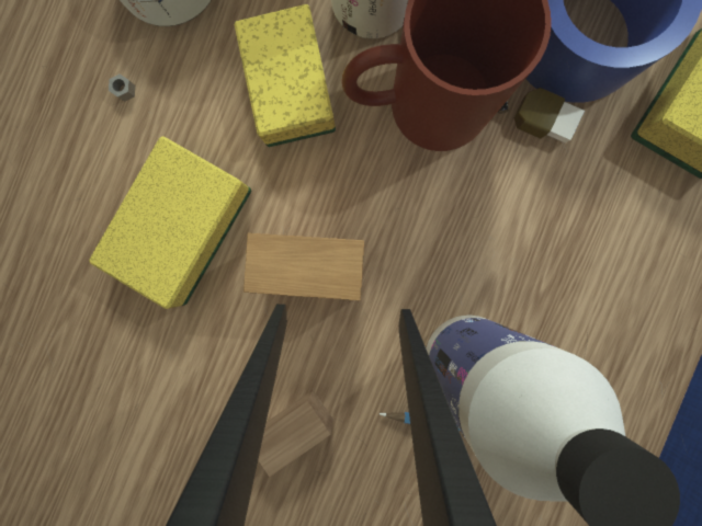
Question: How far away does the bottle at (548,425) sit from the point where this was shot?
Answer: 132 millimetres

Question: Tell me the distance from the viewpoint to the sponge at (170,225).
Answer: 258 millimetres

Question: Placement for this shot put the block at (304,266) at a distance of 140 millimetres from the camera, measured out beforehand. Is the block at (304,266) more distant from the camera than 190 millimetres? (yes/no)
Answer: no

